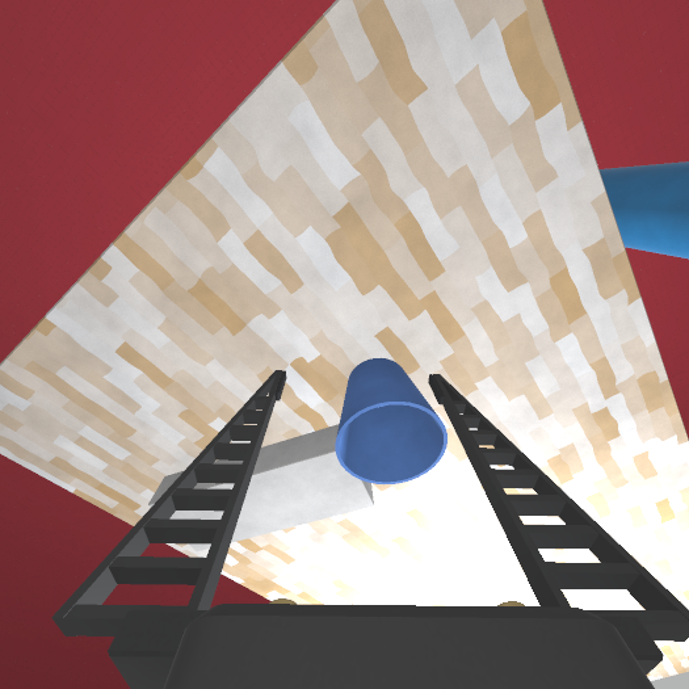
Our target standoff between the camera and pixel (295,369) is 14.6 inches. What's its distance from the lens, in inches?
11.6
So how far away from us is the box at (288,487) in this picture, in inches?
12.5
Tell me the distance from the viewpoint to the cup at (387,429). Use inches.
11.4
